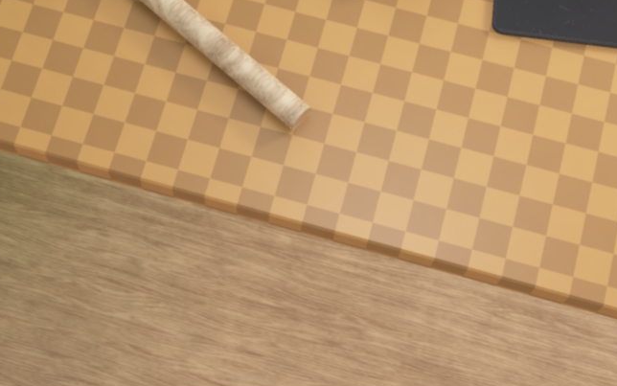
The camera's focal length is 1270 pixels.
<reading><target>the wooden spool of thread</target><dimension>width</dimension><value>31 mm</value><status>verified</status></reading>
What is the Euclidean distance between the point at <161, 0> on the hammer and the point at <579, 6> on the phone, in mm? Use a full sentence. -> The straight-line distance between the point at <161, 0> on the hammer and the point at <579, 6> on the phone is 371 mm.
